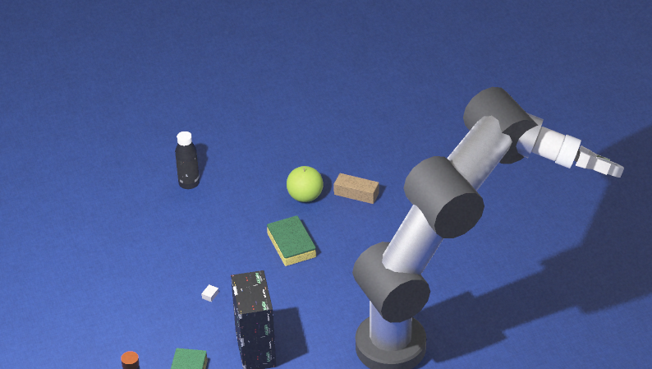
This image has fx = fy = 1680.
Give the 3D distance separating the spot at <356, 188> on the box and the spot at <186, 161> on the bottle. 0.36 meters.
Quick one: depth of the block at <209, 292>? 3.31 meters.
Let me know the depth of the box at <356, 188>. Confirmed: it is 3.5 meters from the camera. 3.5 meters.
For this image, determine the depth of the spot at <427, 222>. 2.99 meters.
